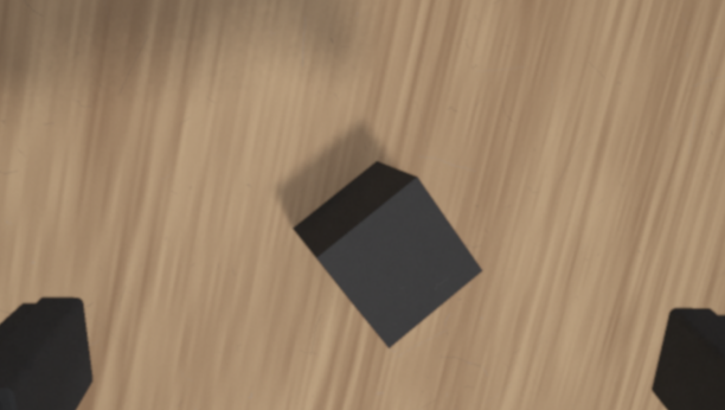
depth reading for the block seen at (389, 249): 21.5 cm.
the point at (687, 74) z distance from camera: 29 cm.
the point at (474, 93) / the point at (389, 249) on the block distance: 8.5 cm.
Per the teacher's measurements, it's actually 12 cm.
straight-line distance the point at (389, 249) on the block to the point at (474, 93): 12 cm.
